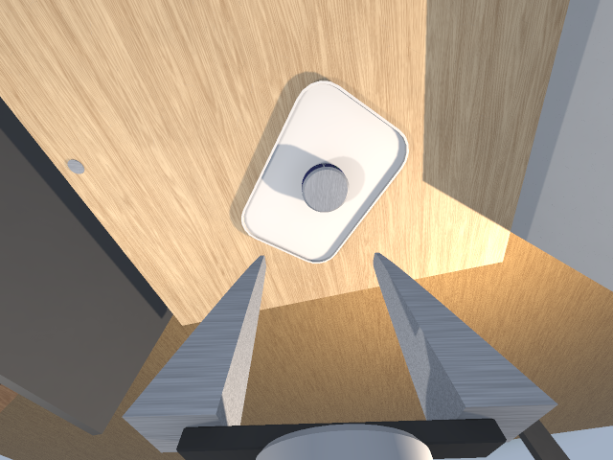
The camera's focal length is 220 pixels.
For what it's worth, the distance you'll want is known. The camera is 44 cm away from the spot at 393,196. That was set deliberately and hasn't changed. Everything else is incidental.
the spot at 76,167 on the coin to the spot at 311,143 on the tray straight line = 41.7 cm
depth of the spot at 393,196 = 44 cm
